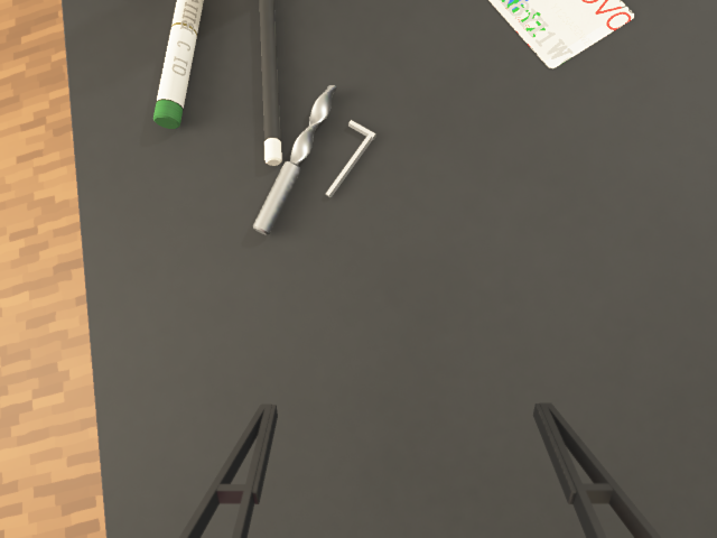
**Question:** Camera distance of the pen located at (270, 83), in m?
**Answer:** 0.276

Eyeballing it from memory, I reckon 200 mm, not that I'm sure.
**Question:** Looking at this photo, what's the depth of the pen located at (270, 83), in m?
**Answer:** 0.276

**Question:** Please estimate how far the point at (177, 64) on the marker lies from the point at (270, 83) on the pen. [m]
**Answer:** 0.057

